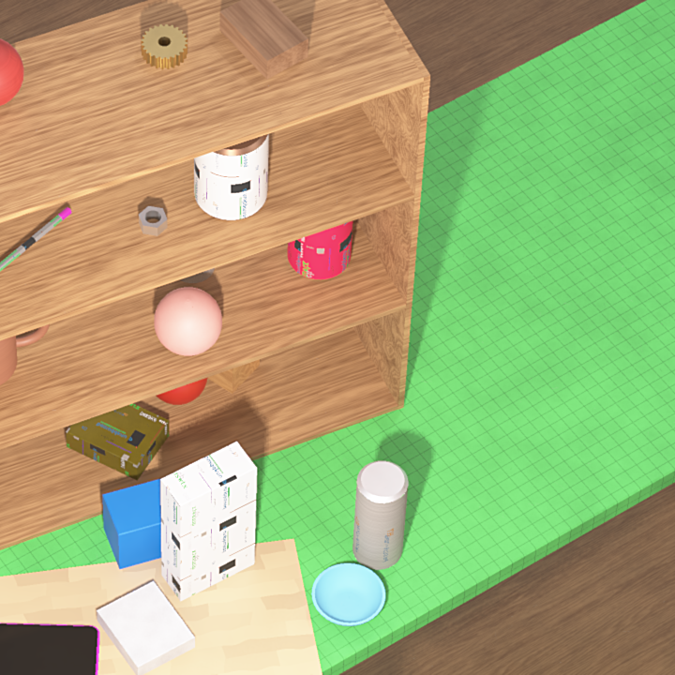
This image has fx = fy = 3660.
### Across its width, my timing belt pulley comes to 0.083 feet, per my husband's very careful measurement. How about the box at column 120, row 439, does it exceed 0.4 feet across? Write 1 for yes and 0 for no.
0

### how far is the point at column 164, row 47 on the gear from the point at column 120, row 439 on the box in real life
It's about 1.8 feet.

